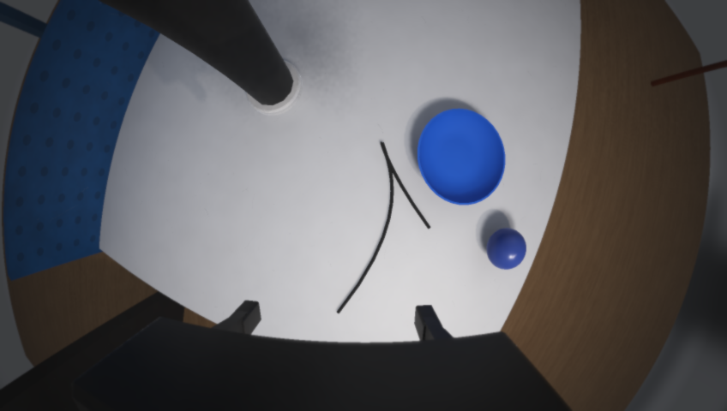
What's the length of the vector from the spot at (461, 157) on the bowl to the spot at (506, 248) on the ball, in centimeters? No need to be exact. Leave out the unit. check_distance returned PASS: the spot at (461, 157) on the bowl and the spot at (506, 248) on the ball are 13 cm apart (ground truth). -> 13
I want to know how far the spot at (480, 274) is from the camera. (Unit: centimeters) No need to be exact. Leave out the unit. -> 35
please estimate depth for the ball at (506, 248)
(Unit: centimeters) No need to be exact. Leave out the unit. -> 30
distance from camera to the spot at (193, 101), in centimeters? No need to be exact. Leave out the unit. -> 32
